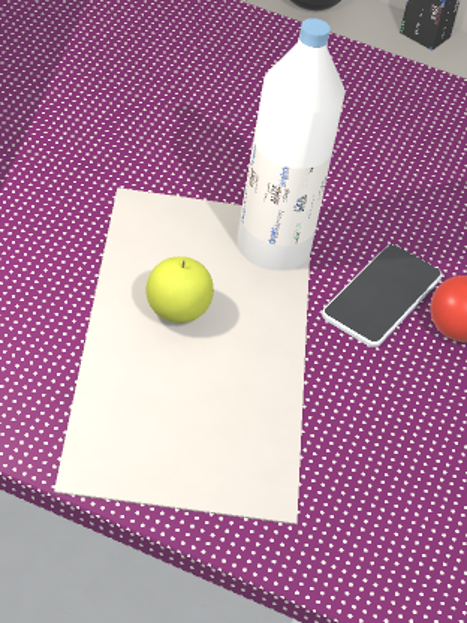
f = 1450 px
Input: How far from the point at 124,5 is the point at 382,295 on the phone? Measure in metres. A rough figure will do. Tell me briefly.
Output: That's roughly 0.6m.
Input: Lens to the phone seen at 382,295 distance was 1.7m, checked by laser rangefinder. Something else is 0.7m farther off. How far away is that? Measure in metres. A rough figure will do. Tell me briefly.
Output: Going by the figure you gave, it's 2.4m.
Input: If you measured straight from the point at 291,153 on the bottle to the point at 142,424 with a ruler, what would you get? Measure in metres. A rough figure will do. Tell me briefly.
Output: It comes to 0.3m.
